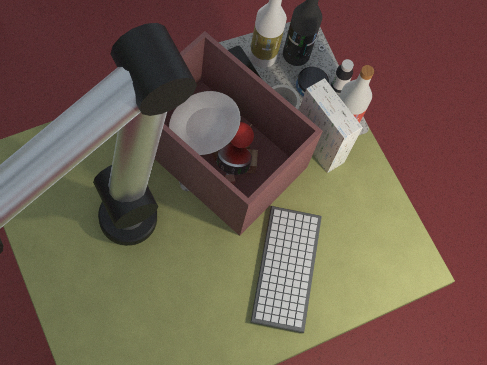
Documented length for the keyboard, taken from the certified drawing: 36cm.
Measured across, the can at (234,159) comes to 10cm.
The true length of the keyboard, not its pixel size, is 36cm.
